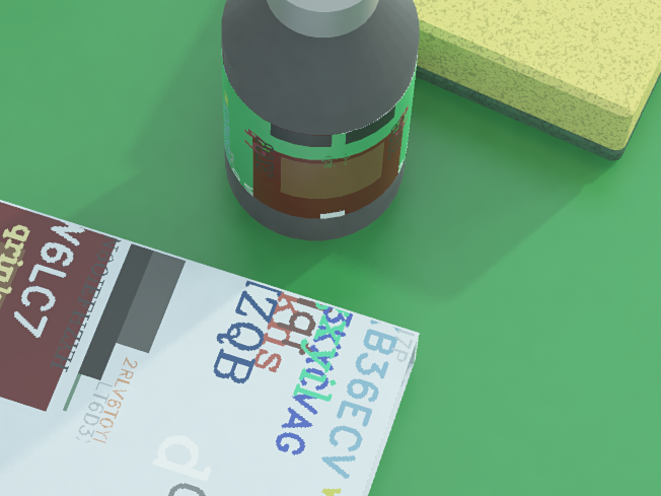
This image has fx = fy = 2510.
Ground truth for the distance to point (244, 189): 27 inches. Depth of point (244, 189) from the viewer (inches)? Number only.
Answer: 27
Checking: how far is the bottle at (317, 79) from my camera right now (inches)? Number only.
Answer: 24.5
